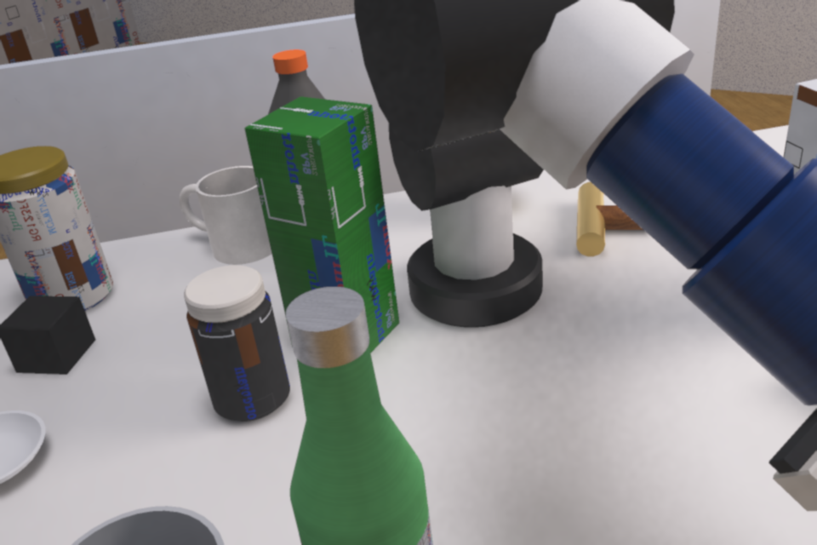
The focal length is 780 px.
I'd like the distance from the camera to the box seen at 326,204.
approximately 562 millimeters
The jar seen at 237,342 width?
approximately 59 millimeters
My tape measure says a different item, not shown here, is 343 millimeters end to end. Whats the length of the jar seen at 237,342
approximately 117 millimeters
